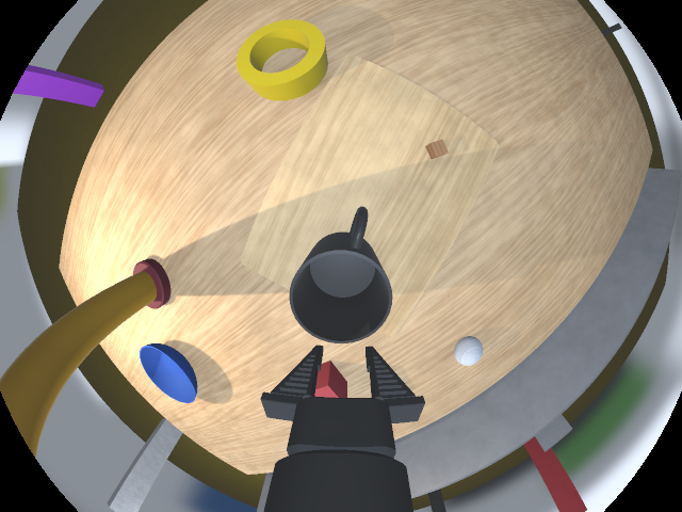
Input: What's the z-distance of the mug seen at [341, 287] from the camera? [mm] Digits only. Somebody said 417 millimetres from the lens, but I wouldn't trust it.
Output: 301
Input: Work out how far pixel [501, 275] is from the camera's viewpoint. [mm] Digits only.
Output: 299
